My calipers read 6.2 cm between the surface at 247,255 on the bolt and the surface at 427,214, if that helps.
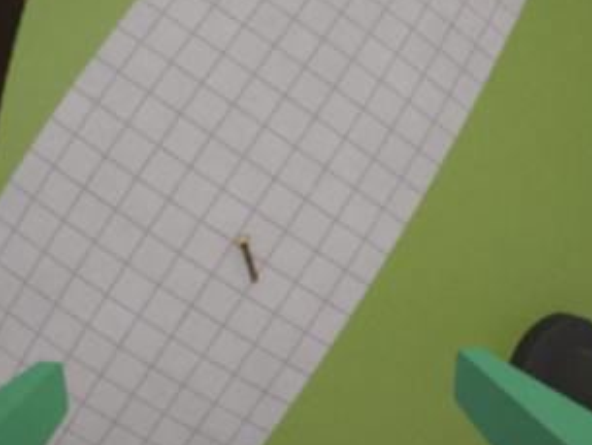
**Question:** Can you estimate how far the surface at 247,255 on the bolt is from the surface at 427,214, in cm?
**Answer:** 6.2 cm.

